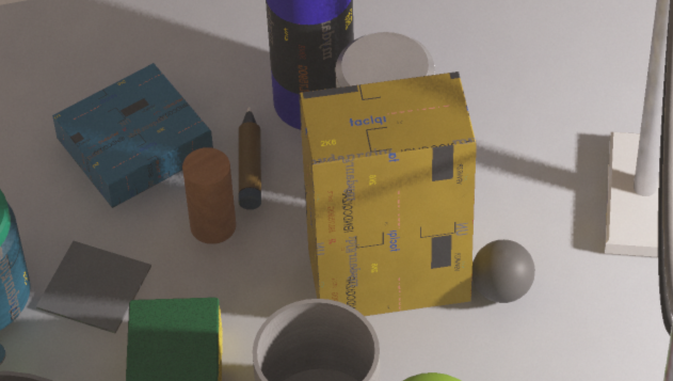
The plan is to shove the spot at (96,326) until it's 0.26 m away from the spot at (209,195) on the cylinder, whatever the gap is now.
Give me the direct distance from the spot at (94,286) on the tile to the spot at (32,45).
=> About 0.23 m, straight-line.
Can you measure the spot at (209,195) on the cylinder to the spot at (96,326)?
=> About 0.12 m.
